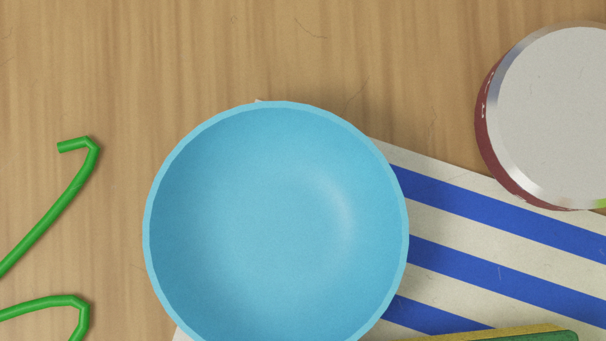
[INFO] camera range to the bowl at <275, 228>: 40 cm
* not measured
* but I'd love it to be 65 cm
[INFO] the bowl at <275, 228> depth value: 40 cm
